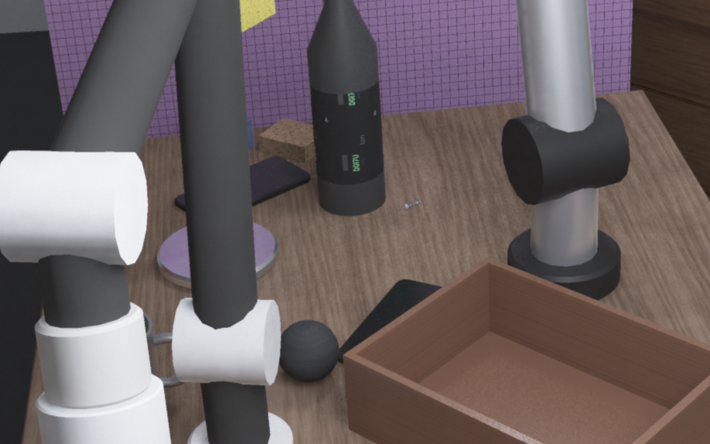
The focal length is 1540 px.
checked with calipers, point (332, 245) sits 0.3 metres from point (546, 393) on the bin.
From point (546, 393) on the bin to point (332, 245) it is 0.3 metres.
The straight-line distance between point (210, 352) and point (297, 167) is 0.5 metres.
